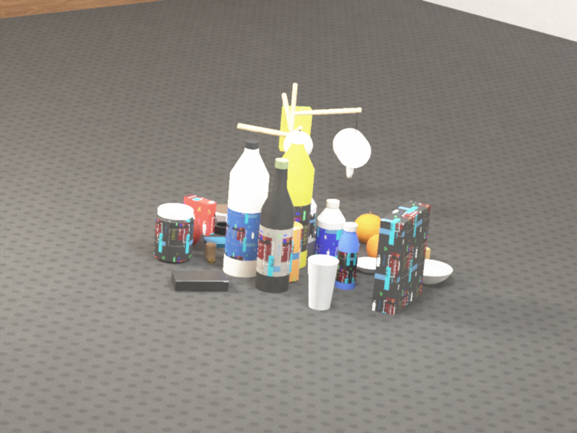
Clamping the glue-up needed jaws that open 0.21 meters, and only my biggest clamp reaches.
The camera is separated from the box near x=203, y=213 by 4.51 meters.
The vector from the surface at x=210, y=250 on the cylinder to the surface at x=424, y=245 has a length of 0.51 meters.
